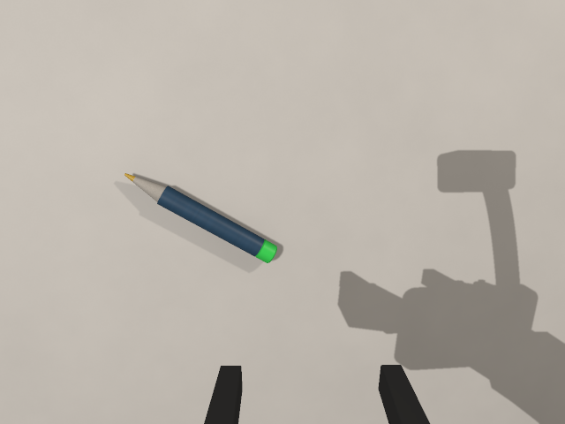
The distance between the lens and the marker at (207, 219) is 24.9 centimeters.
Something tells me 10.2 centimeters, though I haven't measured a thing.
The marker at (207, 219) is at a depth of 24.9 centimeters.
